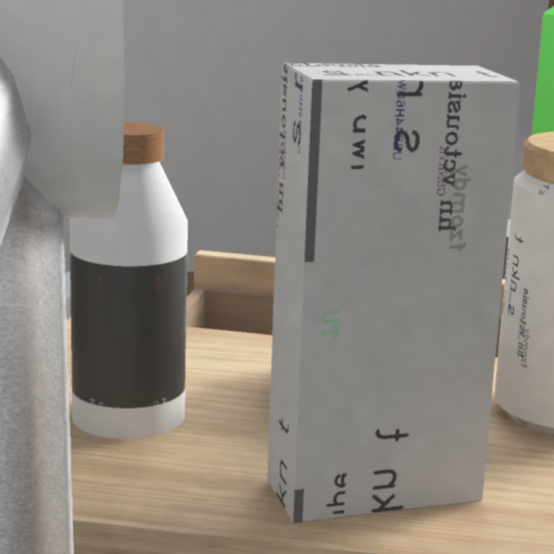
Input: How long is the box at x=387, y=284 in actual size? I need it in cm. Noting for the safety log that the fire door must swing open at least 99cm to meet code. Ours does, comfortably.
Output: 18.3 cm
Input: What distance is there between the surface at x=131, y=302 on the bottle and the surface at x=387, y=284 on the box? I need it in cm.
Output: 13.2 cm
